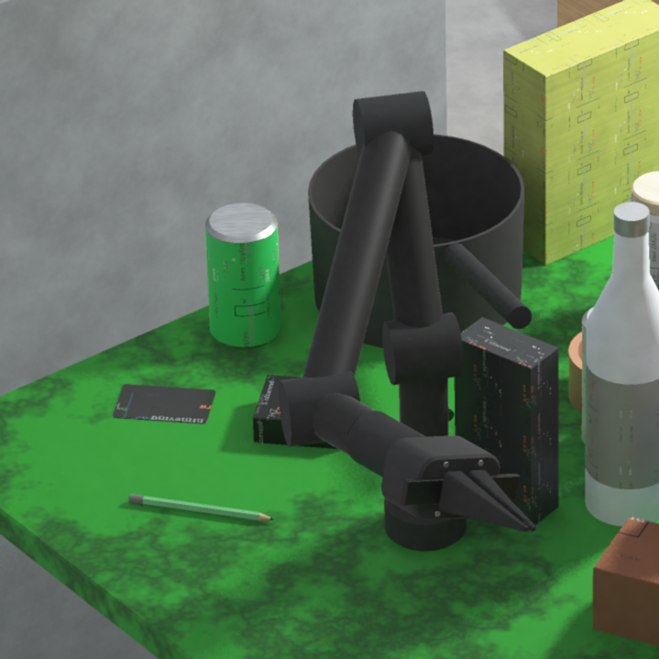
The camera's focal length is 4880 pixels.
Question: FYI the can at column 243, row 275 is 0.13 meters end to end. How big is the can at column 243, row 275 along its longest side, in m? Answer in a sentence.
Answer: The true length of the can at column 243, row 275, not its pixel size, is 0.13 meters.

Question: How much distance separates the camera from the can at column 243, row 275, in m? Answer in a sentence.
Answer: The z-distance from the camera to the can at column 243, row 275 is 4.31 meters.

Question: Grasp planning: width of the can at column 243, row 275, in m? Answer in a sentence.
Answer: Measured across, the can at column 243, row 275 comes to 0.06 meters.

